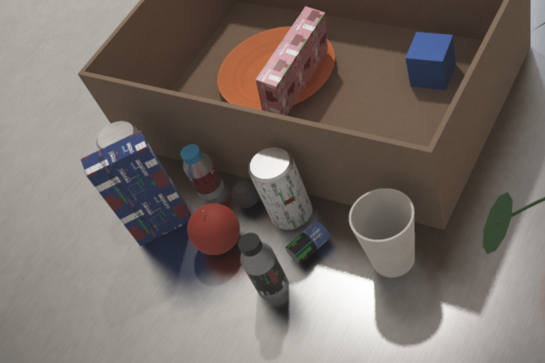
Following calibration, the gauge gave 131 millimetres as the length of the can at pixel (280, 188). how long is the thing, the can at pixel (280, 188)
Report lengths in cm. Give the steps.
Real size ≈ 13.1 cm (given)
There's nothing to calculate: the length is 13.1 cm.
